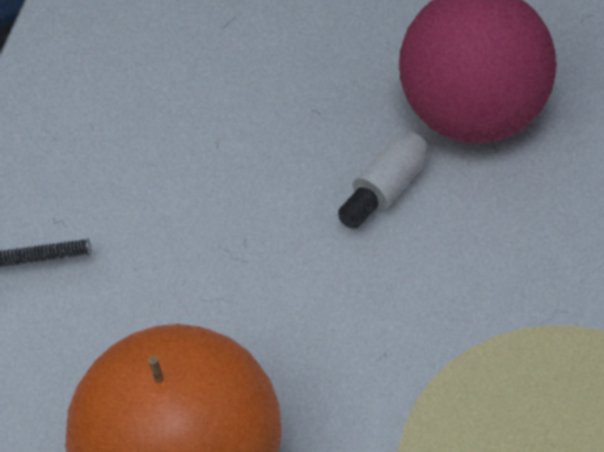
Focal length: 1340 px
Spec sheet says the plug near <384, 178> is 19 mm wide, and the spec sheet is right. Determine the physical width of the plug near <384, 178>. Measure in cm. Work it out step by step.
Real size ≈ 1.9 cm, as given
There's nothing to calculate: the width is 1.9 cm.
